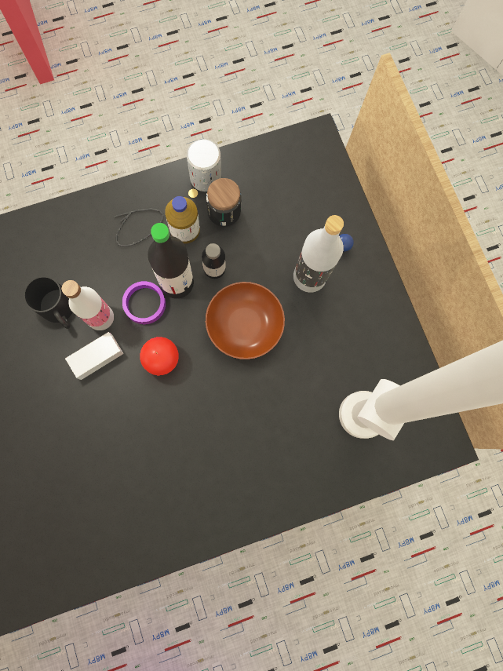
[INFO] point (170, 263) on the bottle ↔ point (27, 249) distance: 42.5 cm
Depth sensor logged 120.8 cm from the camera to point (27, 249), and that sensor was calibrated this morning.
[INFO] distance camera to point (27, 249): 120.8 cm
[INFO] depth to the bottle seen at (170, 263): 99.6 cm
